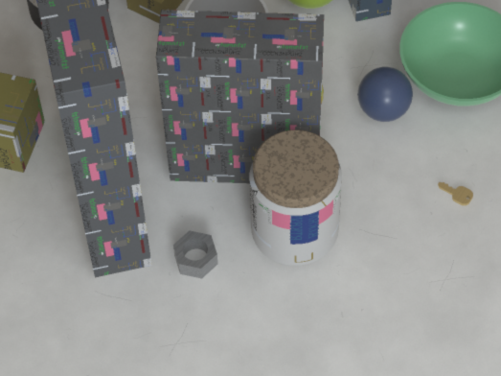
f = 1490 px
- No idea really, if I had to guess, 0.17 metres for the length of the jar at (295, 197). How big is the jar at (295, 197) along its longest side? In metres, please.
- 0.14 metres
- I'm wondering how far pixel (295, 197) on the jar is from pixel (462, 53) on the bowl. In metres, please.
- 0.33 metres
